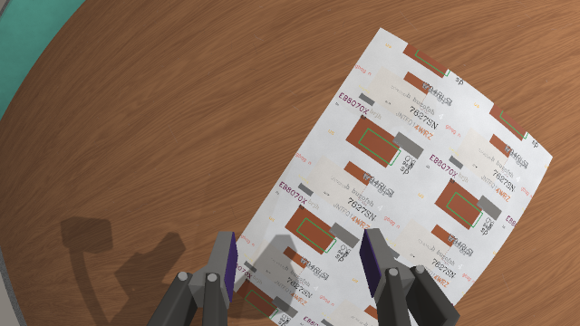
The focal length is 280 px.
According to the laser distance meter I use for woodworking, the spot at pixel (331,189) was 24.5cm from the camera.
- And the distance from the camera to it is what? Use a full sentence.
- The distance between the lens and the spot at pixel (331,189) is 24.5cm.
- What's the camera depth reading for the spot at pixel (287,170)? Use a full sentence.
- The spot at pixel (287,170) sits 25.6cm from the camera.
